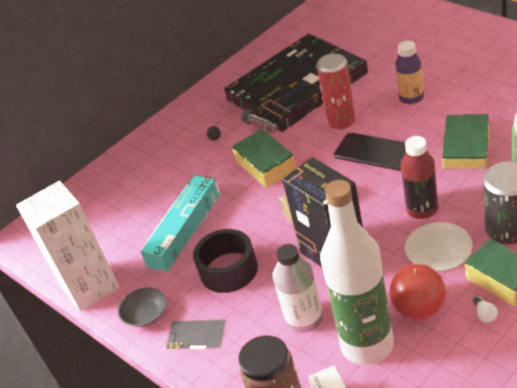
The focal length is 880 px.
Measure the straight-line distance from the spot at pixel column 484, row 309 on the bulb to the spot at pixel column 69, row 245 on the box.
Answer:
Estimated: 61 centimetres.
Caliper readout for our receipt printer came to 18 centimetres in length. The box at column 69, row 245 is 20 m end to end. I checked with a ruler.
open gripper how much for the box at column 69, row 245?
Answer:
Something like 8 centimetres.
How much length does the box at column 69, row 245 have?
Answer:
About 20 centimetres, going by the photo. Is 20 m a typo?
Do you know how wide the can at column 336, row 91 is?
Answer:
Roughly 5 centimetres.
